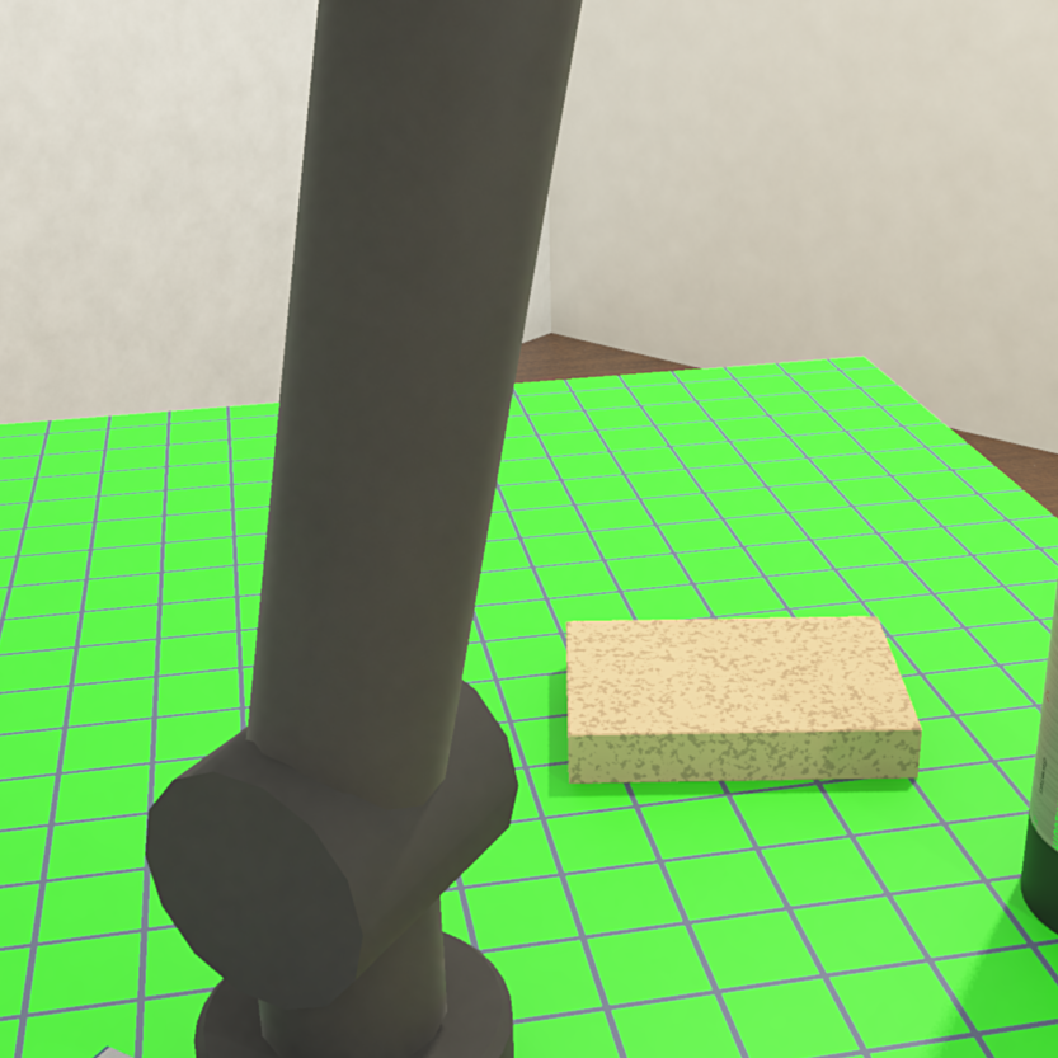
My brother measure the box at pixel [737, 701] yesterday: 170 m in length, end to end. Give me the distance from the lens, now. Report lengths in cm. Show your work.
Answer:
170 m can't be right, so I'll go by the picture.
Physical span ~ 17.4 cm
Edges: (568, 702), (908, 696)
Span in the image = sqrt((908 - 568)**2 + (702 - 696)**2) = 340 px
Focal length ~ 1650 px
Depth = focal length * physical span / span in the image = 1650 * 17.4 / 340 = 84.4 cm
